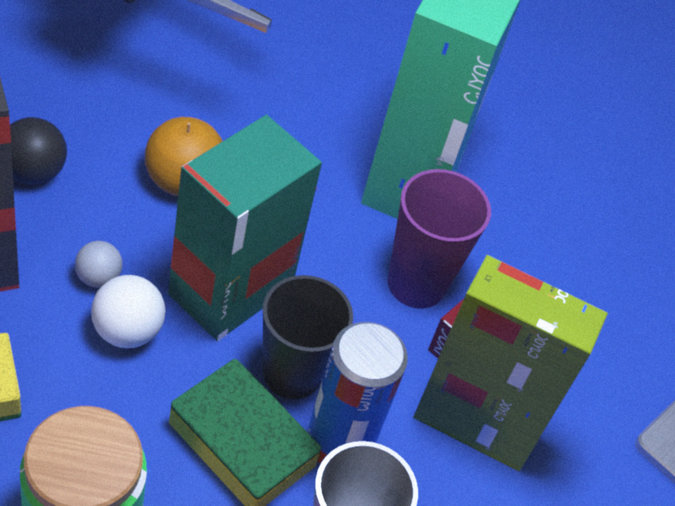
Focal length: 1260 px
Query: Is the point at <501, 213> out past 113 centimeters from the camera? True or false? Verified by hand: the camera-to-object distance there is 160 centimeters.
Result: True
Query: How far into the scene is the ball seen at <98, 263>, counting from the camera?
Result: 139 centimeters
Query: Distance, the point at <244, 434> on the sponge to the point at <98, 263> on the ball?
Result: 26 centimeters
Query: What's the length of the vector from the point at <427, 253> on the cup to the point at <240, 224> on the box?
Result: 24 centimeters
